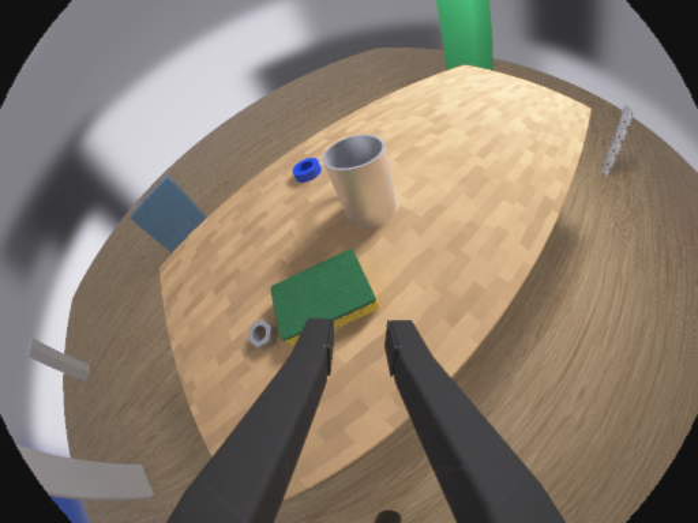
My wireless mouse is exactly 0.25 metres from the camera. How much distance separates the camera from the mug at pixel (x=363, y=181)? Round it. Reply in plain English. It's roughly 0.26 metres from the lens.
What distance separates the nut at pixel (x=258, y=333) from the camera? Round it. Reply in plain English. I'd say 0.28 metres.
